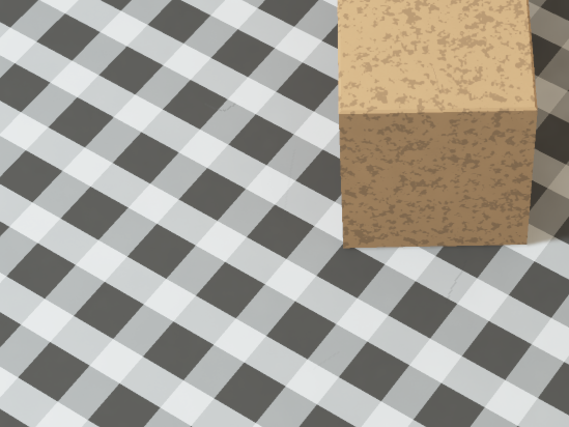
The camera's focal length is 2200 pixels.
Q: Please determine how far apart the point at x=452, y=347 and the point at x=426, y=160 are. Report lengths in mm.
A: 65 millimetres
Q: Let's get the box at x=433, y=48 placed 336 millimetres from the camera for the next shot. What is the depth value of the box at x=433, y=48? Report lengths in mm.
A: 714 millimetres
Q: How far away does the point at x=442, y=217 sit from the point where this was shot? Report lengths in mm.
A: 744 millimetres
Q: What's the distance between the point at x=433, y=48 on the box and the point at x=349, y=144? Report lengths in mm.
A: 42 millimetres
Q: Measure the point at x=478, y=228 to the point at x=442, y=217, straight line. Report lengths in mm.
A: 14 millimetres
